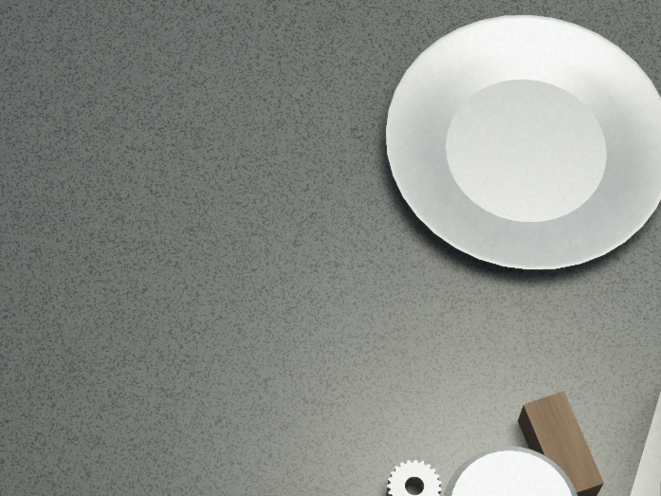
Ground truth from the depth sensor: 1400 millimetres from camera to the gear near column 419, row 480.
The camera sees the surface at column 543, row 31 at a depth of 1566 millimetres.
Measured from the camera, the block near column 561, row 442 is 1391 millimetres away.
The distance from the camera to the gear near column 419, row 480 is 1400 millimetres.
